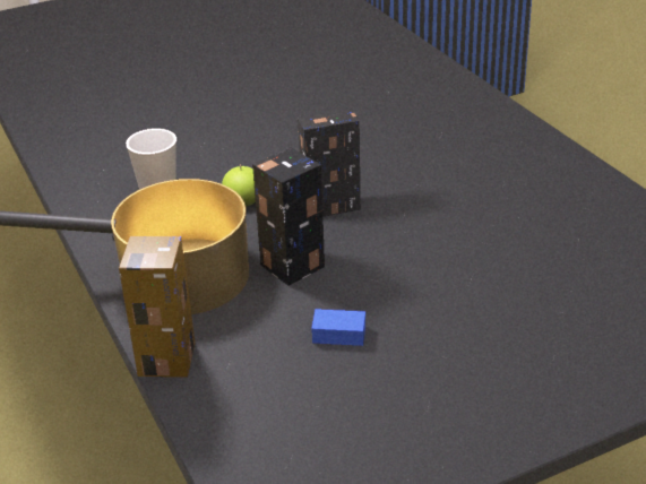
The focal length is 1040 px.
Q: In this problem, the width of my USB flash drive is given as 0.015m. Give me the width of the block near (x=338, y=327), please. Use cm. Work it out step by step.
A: Depth ≈ 146.6 cm
Edges: (338, 344), (339, 311)
Span in the image = sqrt((339 - 338)^2 + (344 - 311)^2) = 33 px
True span = depth * span in the image / focal length = 146.6 * 33 / 1040 = 4.7 cm
